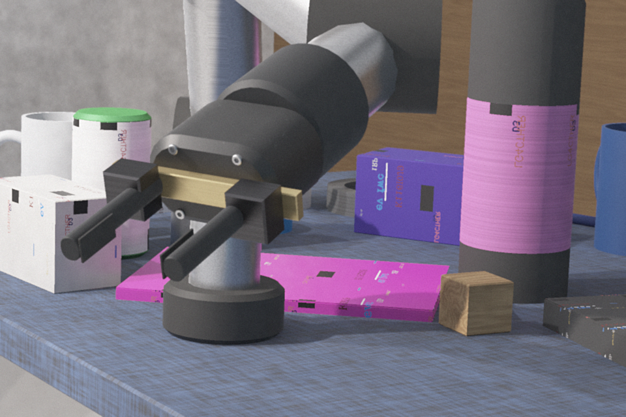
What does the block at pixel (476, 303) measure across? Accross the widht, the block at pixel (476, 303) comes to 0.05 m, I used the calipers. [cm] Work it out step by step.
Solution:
Actual span ≈ 5.0 cm (your figure)
So the width is 5.0 cm.
